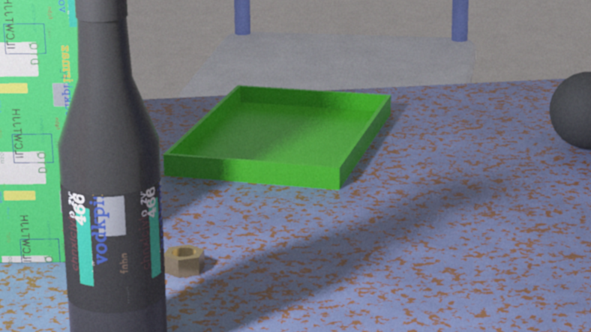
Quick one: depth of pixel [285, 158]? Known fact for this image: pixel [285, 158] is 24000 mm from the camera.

Roughly 1255 mm. The 24000 mm figure must have the wrong number or unit.

